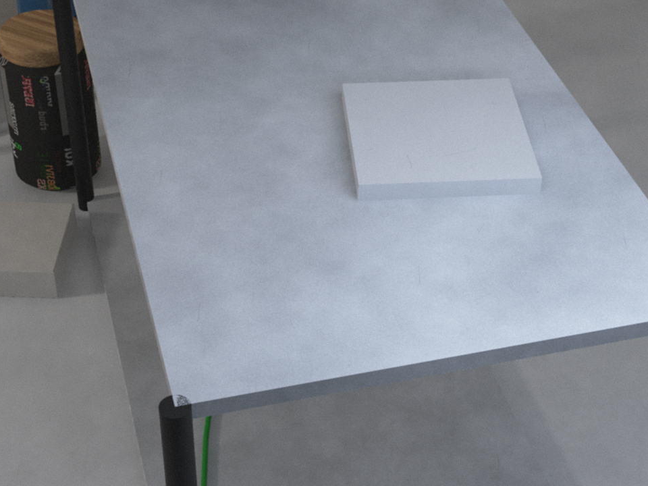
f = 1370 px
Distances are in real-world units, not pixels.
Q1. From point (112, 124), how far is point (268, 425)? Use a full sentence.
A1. Measured in 3D, the distance from point (112, 124) to point (268, 425) is 26.7 centimetres.

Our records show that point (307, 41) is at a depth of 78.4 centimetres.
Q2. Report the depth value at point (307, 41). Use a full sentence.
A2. In camera coordinates, point (307, 41) has a depth of 78.4 centimetres.

